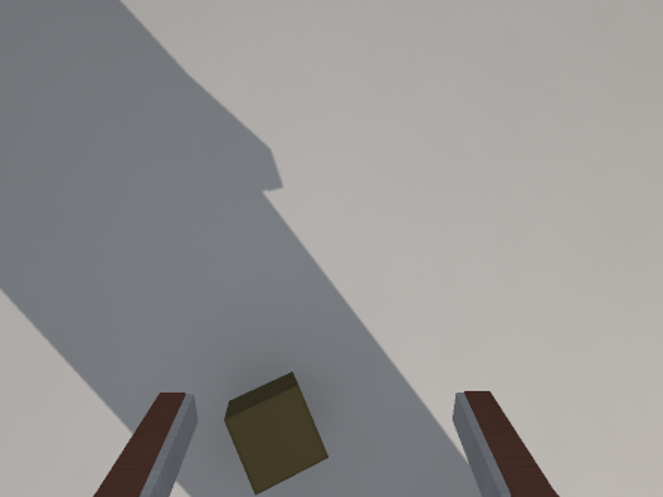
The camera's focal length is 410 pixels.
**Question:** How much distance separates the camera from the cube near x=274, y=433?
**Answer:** About 13.2 centimetres.

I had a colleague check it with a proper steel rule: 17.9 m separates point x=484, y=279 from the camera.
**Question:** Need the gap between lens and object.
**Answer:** Roughly 17.9 centimetres. The 17.9 m figure must have the wrong number or unit.

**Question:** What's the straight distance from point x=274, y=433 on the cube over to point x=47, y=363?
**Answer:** About 8.6 centimetres.

